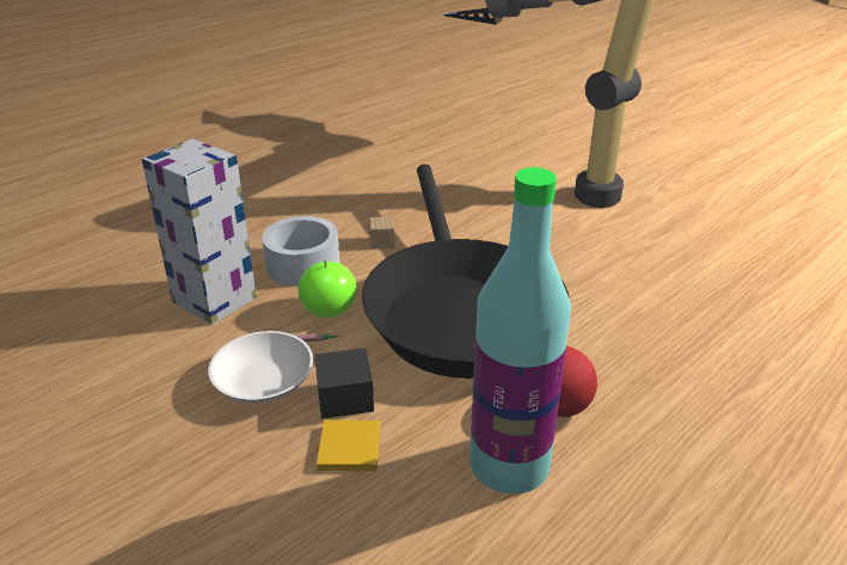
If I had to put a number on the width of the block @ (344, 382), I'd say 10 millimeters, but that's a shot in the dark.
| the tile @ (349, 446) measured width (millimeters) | 55 |
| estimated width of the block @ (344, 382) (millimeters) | 53 |
